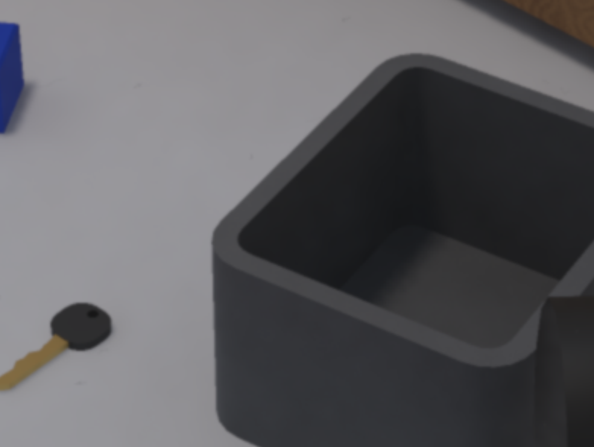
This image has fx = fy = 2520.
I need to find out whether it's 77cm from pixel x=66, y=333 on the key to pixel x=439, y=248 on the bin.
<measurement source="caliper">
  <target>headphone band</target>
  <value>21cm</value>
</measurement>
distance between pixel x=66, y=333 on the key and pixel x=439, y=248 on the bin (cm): 13
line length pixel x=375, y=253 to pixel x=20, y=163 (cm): 14
